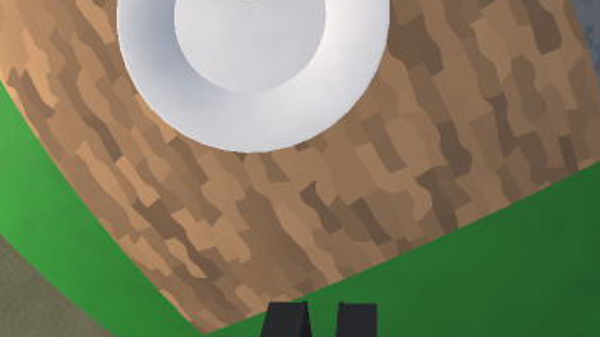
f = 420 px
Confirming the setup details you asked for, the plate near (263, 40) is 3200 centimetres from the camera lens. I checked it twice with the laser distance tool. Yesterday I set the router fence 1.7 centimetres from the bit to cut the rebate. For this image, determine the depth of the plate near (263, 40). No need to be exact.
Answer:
3200 centimetres can't be right. It looks like about 28 centimetres.
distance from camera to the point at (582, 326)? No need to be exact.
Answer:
About 36 centimetres
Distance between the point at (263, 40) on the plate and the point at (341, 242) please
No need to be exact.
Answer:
About 18 centimetres
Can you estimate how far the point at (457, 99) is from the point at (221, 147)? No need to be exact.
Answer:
About 18 centimetres
